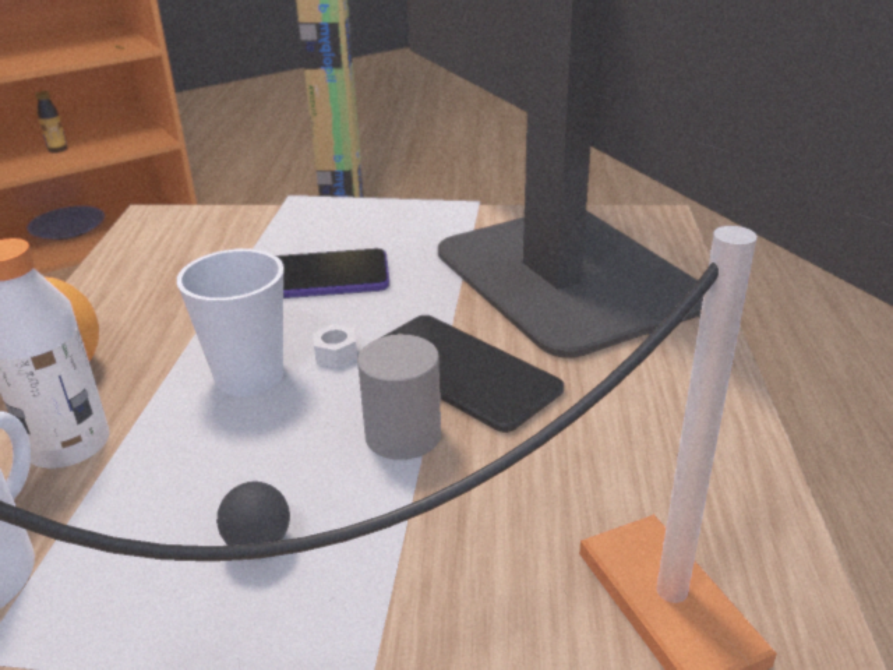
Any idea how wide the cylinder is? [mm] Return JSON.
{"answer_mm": 49}
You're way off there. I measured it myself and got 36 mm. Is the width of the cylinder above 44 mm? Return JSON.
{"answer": false}
